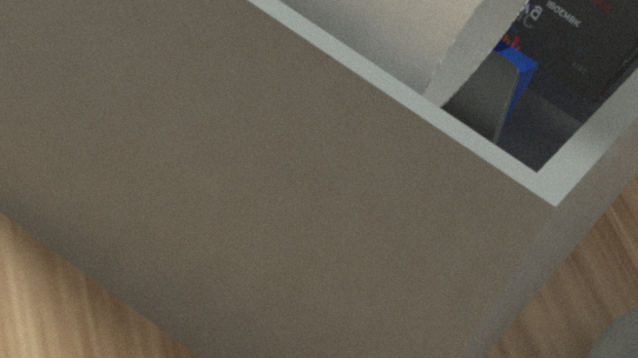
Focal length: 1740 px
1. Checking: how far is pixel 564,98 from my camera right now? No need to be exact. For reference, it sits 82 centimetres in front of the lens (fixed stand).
82 centimetres
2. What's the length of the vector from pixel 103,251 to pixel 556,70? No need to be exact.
around 24 centimetres
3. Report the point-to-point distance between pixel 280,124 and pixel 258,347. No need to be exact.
around 8 centimetres
